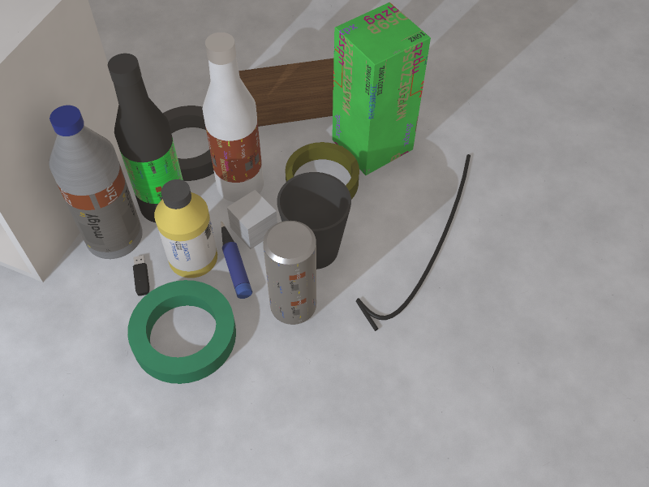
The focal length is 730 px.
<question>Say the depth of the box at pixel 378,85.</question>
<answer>821 mm.</answer>
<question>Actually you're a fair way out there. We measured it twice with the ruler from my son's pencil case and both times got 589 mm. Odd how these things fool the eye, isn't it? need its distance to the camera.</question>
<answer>589 mm.</answer>
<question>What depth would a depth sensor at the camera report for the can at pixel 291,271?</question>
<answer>522 mm.</answer>
